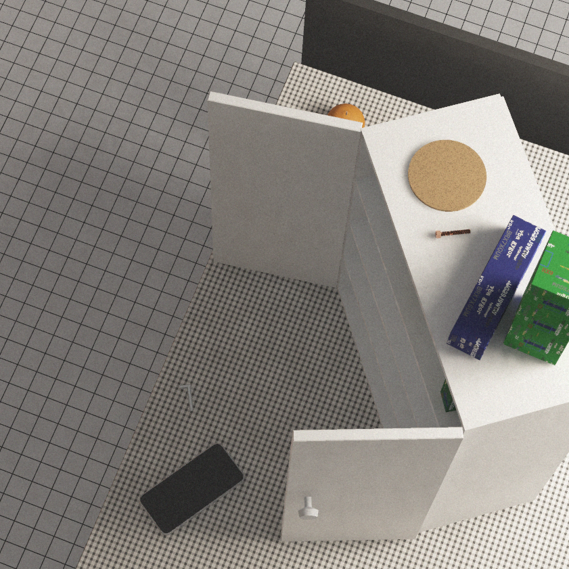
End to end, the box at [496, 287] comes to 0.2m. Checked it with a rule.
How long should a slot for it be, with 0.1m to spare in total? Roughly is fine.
0.3m
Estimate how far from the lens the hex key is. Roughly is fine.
2.7m
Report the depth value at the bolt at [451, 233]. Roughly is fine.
2.1m
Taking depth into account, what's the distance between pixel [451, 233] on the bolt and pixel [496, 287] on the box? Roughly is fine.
0.1m
